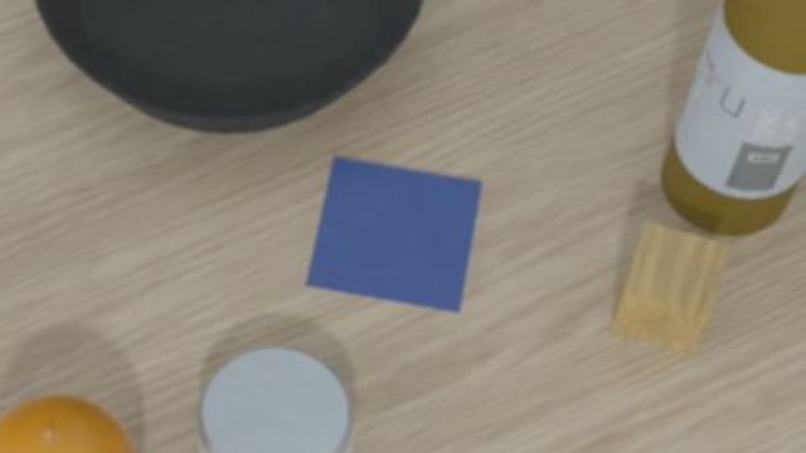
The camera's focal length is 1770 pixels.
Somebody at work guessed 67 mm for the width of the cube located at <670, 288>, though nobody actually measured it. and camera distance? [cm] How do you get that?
Actual size ≈ 4.8 cm
Edge pixels: (626, 276), (713, 301)
Size in the image = √((713 − 626)² + (301 − 276)²) = 91 px
Distance from the camera = focal length × actual size / size in the image = 1770 × 4.8 / 91 = 93.4 cm
